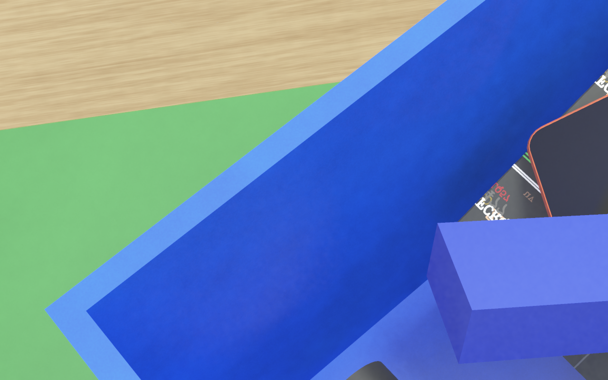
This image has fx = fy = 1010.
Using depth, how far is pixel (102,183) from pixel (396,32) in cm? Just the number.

58

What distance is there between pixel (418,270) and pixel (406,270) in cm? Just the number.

1.5

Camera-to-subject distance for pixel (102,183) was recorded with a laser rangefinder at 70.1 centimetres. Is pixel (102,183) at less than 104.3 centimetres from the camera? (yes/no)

yes

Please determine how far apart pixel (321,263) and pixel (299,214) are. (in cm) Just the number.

5.9

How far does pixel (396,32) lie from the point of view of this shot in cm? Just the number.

123.5

